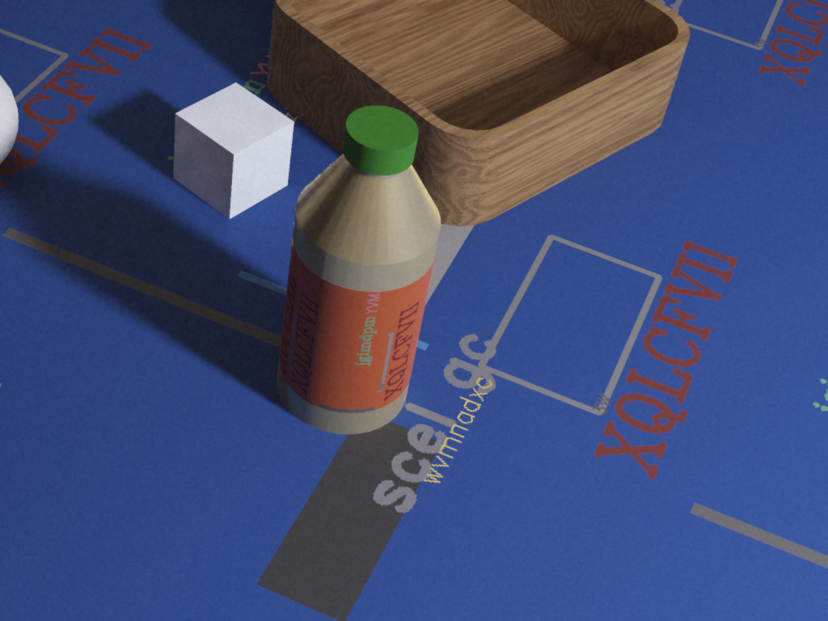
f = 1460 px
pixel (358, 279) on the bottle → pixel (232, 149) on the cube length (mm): 170
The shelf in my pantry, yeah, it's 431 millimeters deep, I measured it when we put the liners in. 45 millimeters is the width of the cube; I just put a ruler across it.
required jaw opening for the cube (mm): 45
